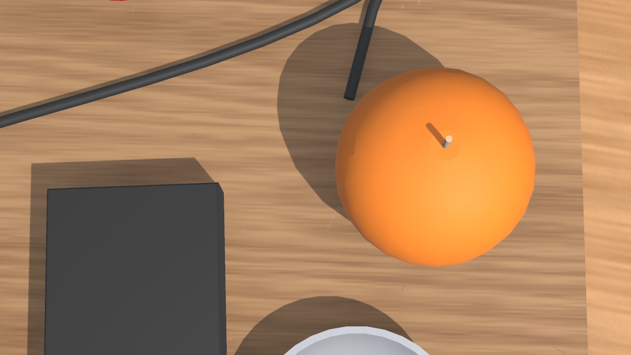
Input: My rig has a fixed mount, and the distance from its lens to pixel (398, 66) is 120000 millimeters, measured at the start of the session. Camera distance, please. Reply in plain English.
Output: That 120000 millimeters doesn't fit this picture. I'd estimate 457 millimeters.
